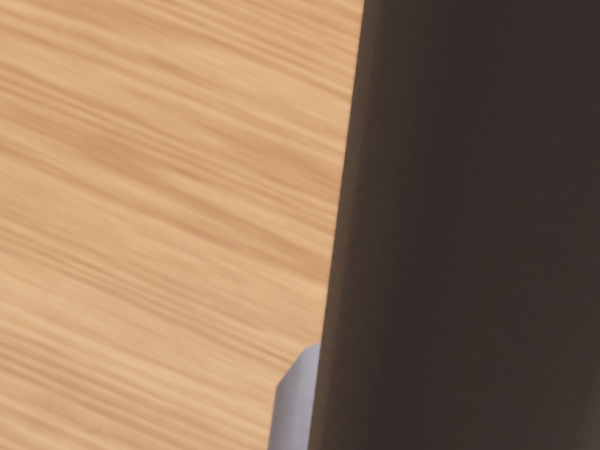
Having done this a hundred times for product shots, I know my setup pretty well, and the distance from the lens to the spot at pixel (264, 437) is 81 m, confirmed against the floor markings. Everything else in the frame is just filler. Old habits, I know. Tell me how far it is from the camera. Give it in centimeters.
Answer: About 80.8 centimetres, going by the photo. Is 81 m a typo?
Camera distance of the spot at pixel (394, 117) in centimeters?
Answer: Roughly 46.2 centimetres.
